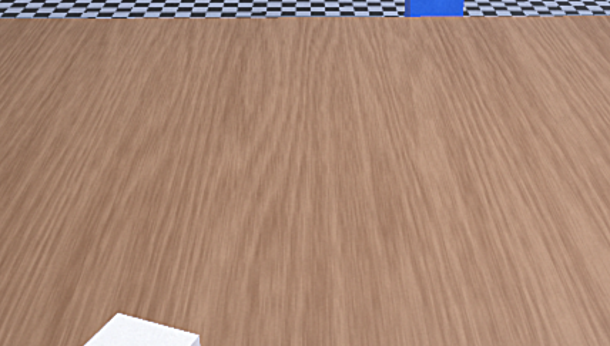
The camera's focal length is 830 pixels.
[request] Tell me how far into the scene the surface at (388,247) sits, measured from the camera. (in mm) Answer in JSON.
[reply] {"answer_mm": 348}
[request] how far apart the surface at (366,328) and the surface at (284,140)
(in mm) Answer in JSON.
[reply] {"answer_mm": 153}
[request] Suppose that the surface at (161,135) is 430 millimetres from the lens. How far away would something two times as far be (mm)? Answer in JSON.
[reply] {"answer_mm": 860}
